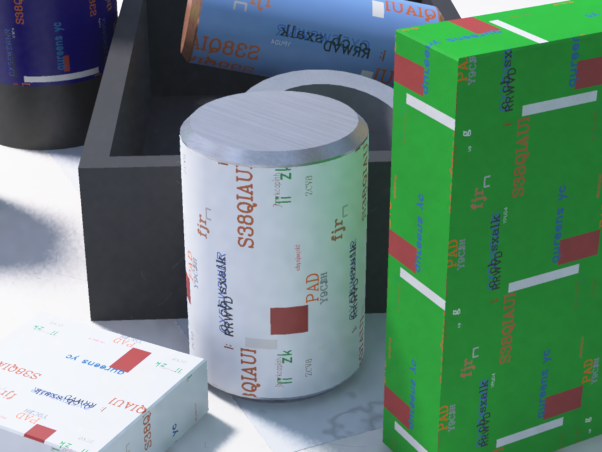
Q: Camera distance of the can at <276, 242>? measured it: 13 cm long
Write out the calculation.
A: Physical span ≈ 13.0 cm (given)
Opposite edges: (274, 90), (274, 402)
Span in pixels = 402 - 90 = 312 px
Focal length ≈ 1280 px
Distance from the camera = focal length · physical span / span in pixels = 1280 · 13.0 / 312 = 53.3 cm
